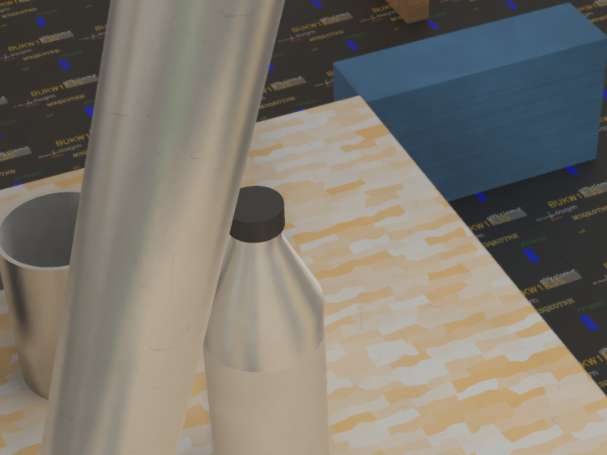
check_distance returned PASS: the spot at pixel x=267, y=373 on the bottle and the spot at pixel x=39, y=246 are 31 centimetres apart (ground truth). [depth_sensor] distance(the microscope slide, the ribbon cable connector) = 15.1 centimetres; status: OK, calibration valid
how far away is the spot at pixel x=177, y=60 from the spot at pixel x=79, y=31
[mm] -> About 3359 mm.
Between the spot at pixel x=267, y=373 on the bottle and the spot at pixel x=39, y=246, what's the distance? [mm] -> 310 mm.
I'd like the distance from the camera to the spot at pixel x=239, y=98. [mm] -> About 494 mm.
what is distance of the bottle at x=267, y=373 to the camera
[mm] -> About 1016 mm.
